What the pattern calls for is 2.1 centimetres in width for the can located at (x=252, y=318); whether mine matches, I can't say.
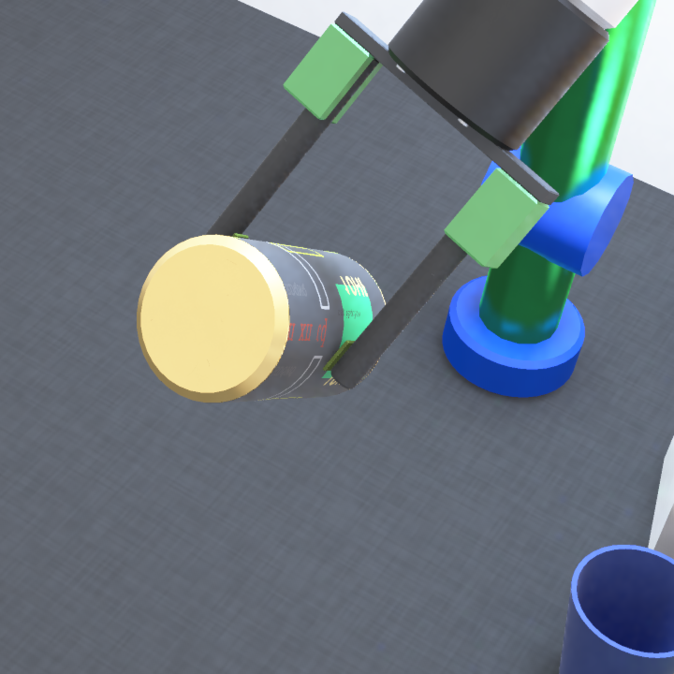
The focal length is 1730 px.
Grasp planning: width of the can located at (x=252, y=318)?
Approximately 6.5 centimetres.
